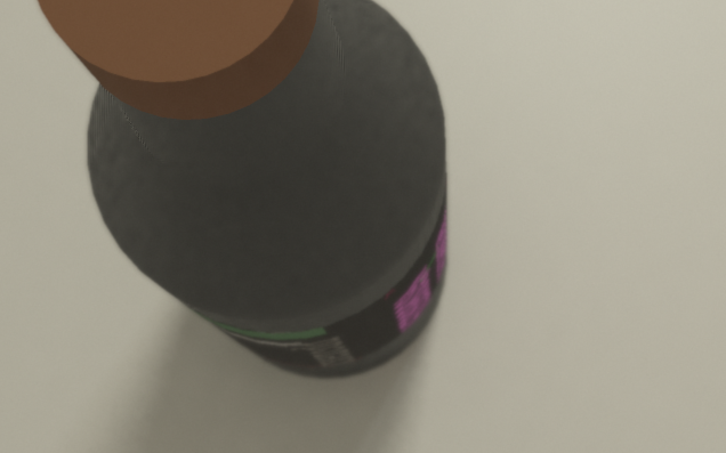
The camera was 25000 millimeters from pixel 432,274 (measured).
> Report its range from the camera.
I think there's been a mix-up: it looks like 323 millimeters, not 25000 millimeters.
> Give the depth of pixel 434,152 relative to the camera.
Looks like 253 millimeters.
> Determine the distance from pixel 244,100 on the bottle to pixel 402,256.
Close to 81 millimeters.
